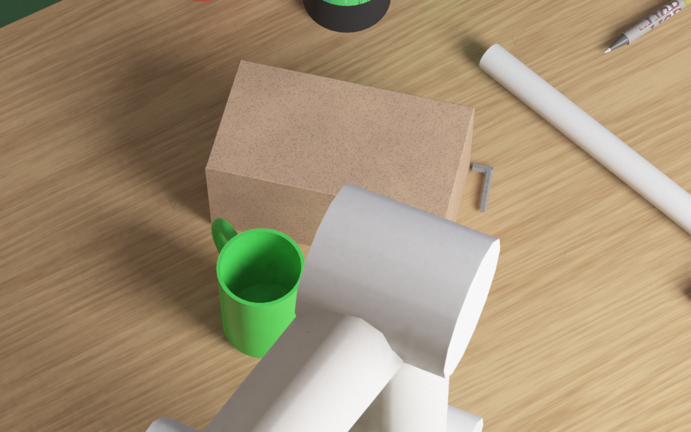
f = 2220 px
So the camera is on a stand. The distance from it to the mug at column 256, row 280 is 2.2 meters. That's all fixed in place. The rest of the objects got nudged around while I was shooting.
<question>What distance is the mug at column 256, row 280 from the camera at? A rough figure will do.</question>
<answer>2.2 meters</answer>
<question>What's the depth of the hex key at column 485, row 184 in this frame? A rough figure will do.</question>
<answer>2.3 meters</answer>
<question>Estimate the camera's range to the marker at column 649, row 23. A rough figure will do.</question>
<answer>2.4 meters</answer>
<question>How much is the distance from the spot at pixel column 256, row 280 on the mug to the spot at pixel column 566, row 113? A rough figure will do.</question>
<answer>0.4 meters</answer>
